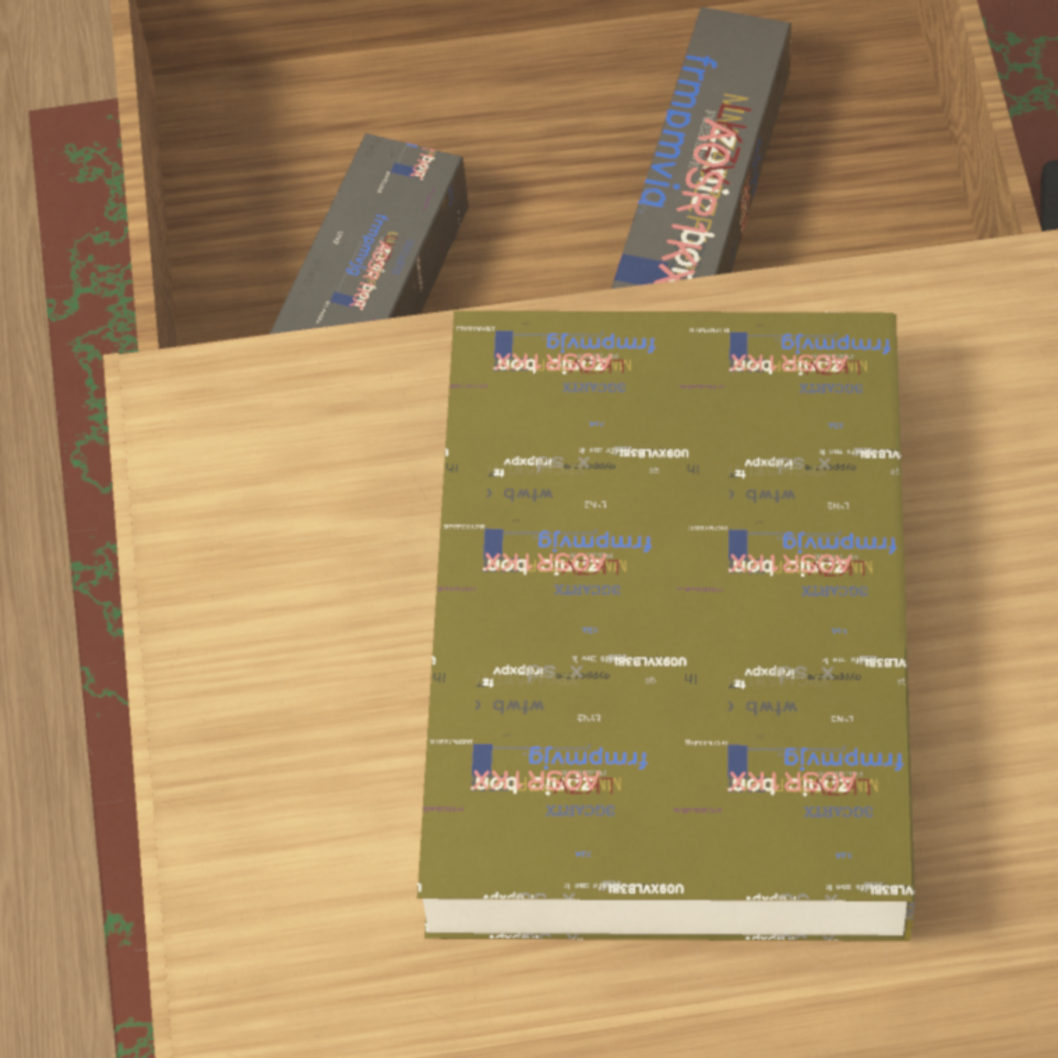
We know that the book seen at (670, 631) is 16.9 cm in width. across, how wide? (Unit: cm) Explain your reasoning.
Actual span ≈ 16.9 cm (given)
No estimate is needed, so the answer is 16.9 cm.
